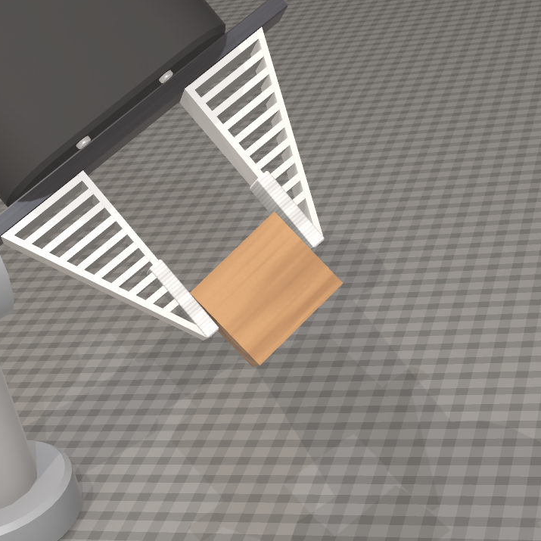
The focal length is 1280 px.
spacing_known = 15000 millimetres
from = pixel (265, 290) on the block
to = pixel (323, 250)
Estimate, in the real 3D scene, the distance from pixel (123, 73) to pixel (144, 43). Approximately 12 millimetres
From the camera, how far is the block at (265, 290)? Approximately 418 millimetres
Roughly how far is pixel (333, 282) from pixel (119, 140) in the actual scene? Approximately 84 millimetres
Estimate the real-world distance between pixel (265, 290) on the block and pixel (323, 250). About 792 millimetres, going by the photo. Is 15000 millimetres a typo?
